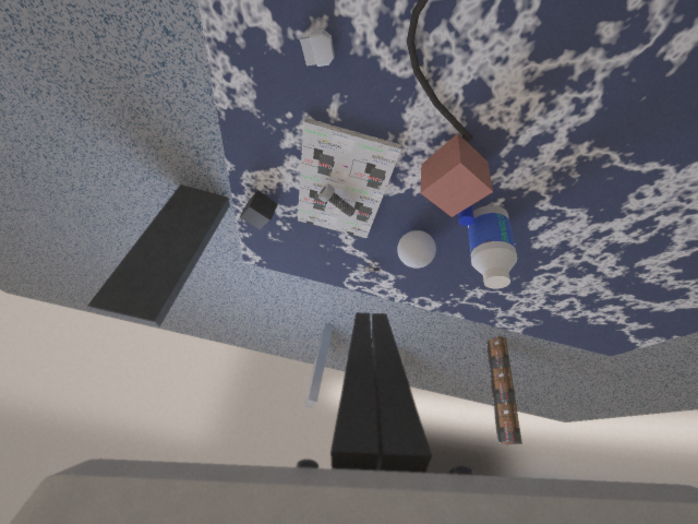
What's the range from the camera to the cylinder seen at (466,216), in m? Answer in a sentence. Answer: Relative to the camera, the cylinder seen at (466,216) sits at a depth of 0.384 m.
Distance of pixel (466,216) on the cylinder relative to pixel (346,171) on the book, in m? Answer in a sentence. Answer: Between pixel (346,171) on the book and pixel (466,216) on the cylinder, the distance is 0.172 m.
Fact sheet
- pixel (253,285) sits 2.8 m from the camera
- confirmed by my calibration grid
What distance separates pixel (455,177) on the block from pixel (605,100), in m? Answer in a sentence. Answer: As the crow flies, pixel (455,177) on the block to pixel (605,100) is 0.162 m.
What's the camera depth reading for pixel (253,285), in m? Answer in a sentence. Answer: The depth at pixel (253,285) is 2.8 m.
